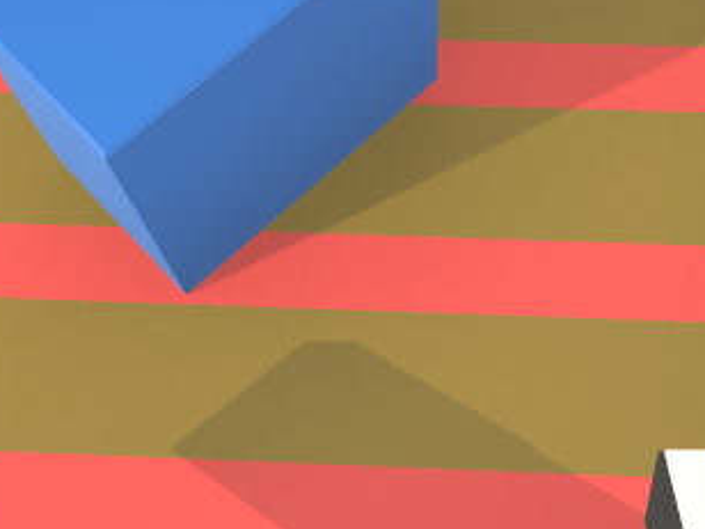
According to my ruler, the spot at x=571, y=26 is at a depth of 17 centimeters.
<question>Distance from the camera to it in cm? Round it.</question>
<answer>17 centimeters.</answer>
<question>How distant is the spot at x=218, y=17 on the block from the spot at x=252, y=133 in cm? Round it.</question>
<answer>2 centimeters</answer>
